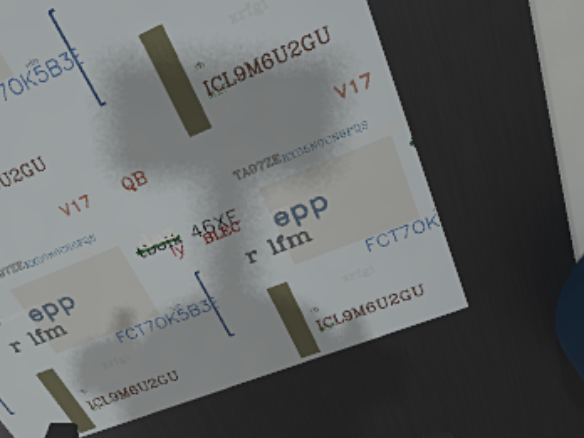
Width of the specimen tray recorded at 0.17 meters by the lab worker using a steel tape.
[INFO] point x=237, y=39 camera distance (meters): 0.223
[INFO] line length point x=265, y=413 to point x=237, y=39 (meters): 0.166
